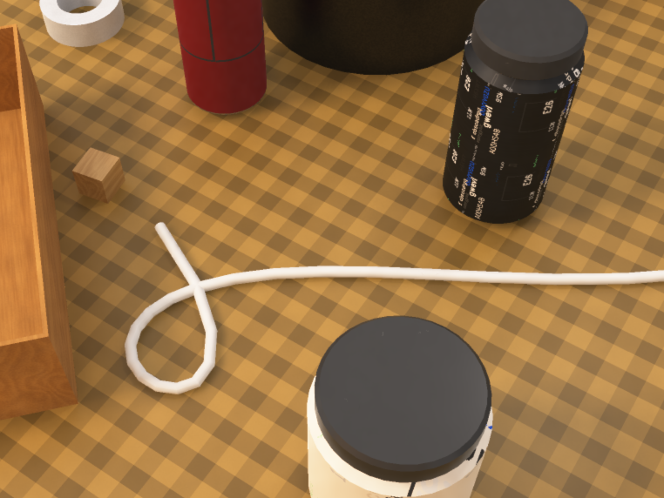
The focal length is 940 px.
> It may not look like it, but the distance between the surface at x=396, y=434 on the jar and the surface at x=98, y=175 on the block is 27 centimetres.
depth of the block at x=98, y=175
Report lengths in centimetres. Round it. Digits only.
55
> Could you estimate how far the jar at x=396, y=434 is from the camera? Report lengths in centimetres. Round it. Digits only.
37
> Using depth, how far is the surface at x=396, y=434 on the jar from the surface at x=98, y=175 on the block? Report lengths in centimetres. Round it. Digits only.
27
